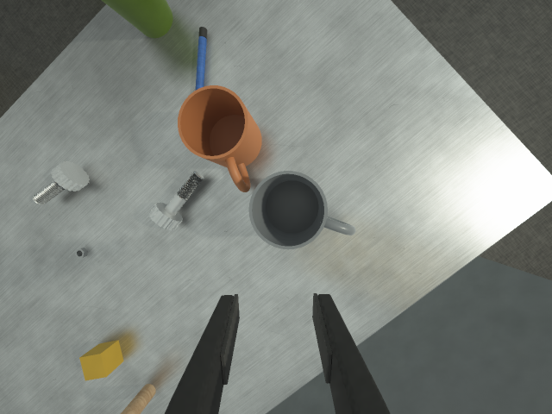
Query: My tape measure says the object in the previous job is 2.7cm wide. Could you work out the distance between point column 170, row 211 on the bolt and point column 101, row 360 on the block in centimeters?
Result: 21.6 cm
